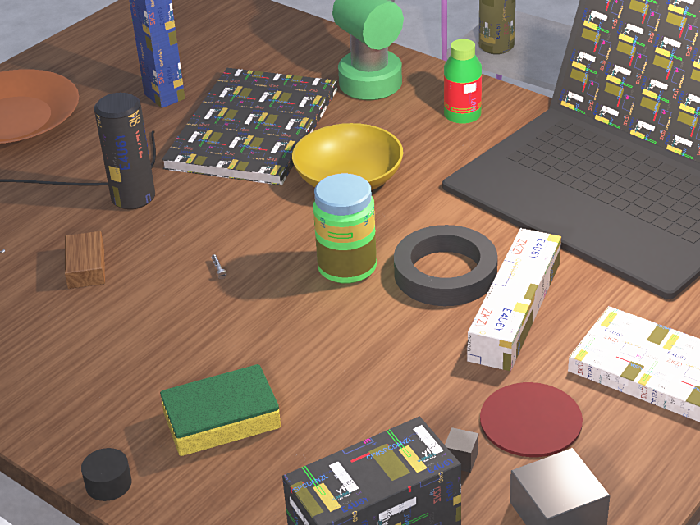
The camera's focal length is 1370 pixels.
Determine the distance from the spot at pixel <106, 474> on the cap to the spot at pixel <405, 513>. 285 millimeters
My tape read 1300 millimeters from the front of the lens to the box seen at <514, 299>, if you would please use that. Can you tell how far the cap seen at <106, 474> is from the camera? 1166 millimeters
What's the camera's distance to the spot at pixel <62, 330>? 1353 millimeters
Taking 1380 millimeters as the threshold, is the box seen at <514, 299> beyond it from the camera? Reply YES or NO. NO
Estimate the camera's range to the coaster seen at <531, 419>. 1221 millimeters
